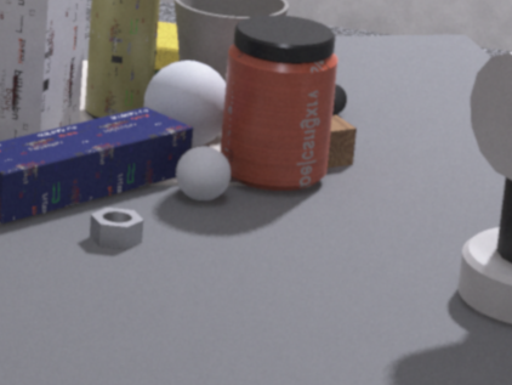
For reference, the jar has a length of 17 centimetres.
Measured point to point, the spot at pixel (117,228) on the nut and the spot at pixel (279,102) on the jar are 22 centimetres apart.
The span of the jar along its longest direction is 17 centimetres.
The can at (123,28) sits 250 centimetres from the camera.
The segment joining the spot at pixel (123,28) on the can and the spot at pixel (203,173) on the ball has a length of 23 centimetres.
